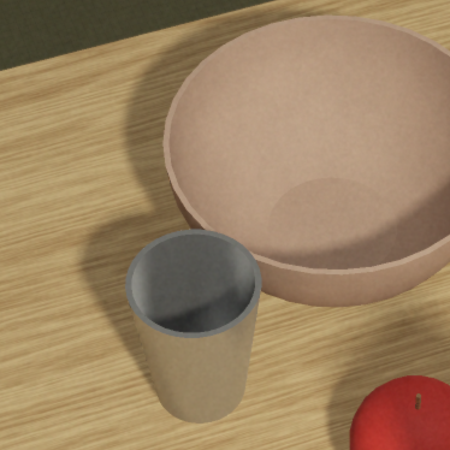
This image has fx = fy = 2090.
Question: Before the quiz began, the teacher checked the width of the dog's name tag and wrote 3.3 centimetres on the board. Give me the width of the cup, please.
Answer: Approximately 5.6 centimetres

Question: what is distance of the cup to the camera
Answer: Approximately 105.2 centimetres

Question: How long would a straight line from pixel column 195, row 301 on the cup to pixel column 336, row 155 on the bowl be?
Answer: Approximately 14.7 centimetres

